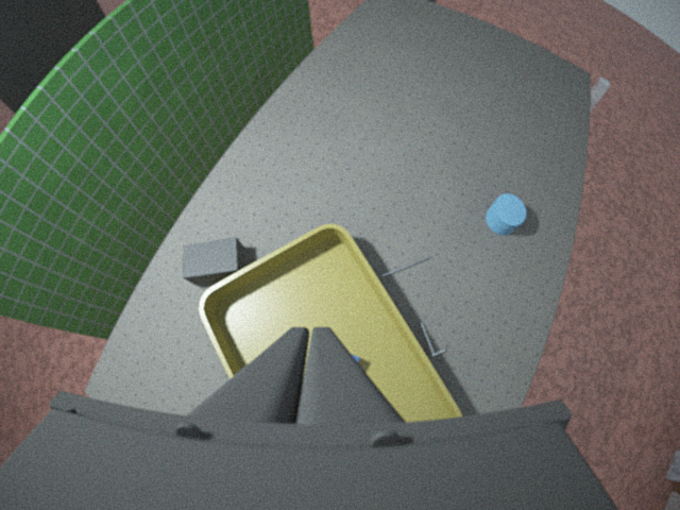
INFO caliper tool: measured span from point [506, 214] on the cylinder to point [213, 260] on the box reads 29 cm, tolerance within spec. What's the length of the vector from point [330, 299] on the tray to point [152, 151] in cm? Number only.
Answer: 37.5
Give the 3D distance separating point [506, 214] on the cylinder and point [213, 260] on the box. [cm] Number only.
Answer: 29
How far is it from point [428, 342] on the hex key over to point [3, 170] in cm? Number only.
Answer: 48.7
